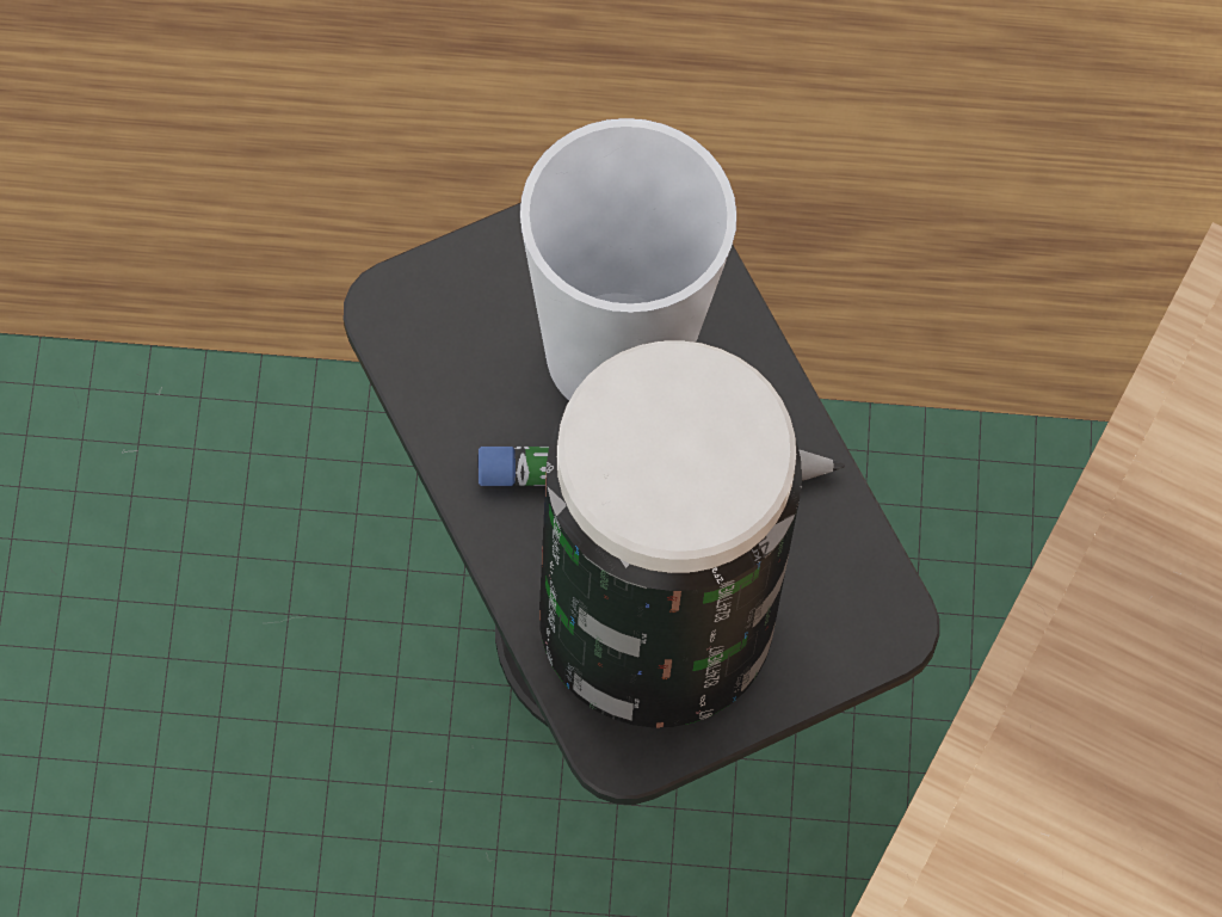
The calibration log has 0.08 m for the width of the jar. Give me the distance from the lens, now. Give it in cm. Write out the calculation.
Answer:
Real size = 8.0 cm (as stated)
Opposite edges: (544, 518), (789, 549)
Size in pixels = √((789 - 544)² + (549 - 518)²) = 247 px
Focal length ≈ 4090 px
Distance = focal length × real size / size in pixels = 4090 × 8.0 / 247 = 132.5 cm
